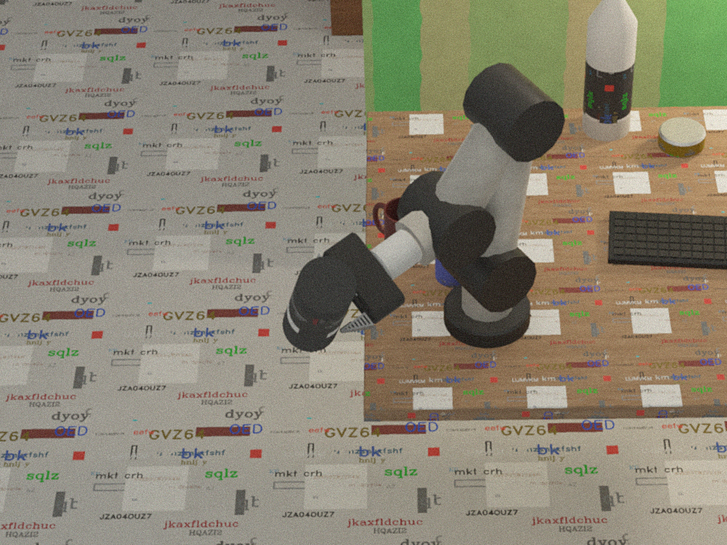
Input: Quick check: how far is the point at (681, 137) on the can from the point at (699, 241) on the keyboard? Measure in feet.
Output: 0.9 feet
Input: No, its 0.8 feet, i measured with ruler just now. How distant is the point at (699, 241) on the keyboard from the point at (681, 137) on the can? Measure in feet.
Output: 0.8 feet
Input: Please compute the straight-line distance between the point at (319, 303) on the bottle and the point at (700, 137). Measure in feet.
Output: 3 feet
